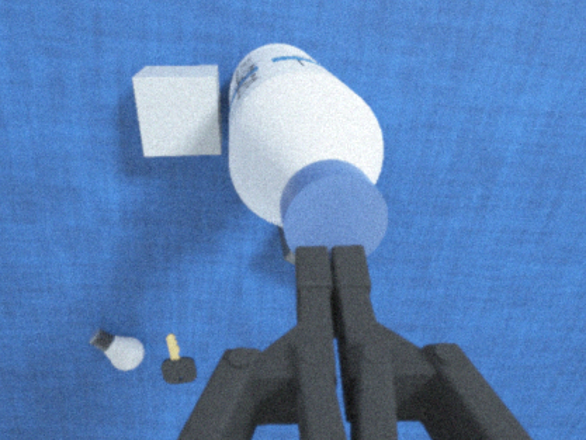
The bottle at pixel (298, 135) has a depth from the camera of 14 cm.
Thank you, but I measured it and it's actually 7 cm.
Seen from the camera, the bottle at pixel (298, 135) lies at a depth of 7 cm.
